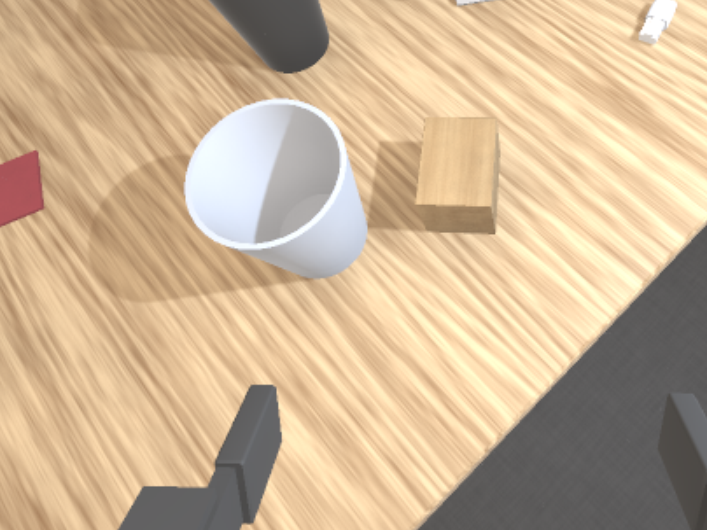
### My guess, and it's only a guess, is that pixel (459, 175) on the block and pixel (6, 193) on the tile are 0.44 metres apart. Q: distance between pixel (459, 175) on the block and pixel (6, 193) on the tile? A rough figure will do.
About 0.33 metres

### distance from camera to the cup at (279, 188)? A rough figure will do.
About 0.38 metres

